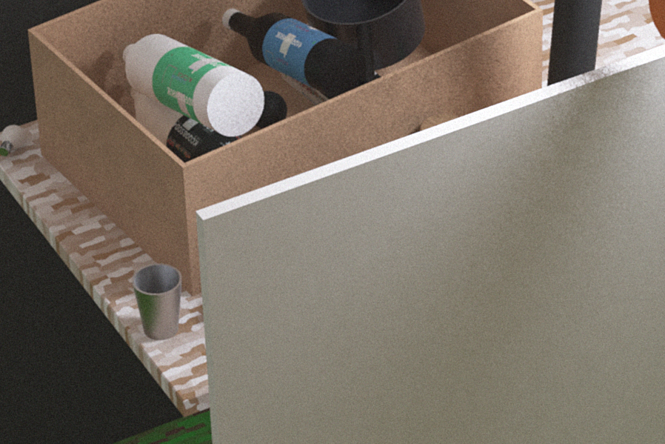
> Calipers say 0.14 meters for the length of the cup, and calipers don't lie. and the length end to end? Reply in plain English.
The stated value is 0.14 meters.
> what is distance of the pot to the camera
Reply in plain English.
6.51 meters.
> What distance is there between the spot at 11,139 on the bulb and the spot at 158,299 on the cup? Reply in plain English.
I get 0.69 meters.
